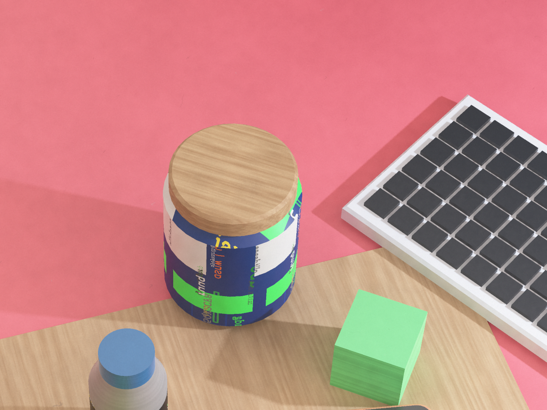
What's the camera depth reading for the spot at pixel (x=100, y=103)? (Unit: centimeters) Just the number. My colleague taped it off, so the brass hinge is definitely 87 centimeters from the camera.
115.1
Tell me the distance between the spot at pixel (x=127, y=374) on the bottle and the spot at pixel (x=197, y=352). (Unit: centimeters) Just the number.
12.3
